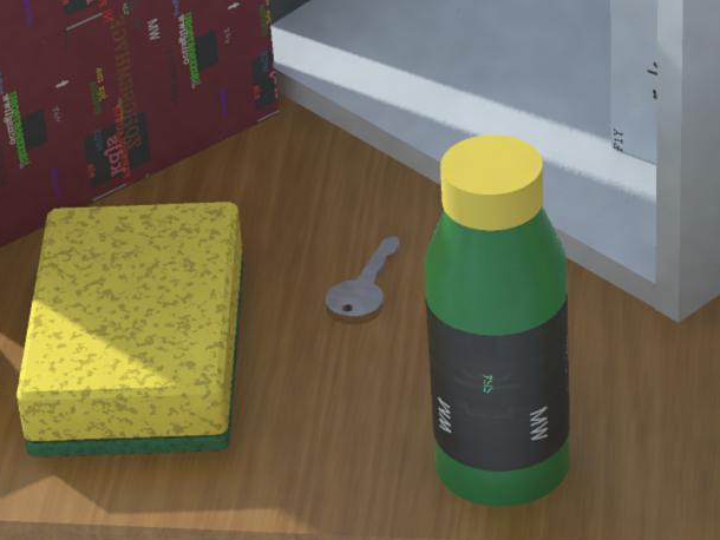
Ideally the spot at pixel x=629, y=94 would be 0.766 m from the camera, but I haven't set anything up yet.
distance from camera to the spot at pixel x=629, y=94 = 0.992 m
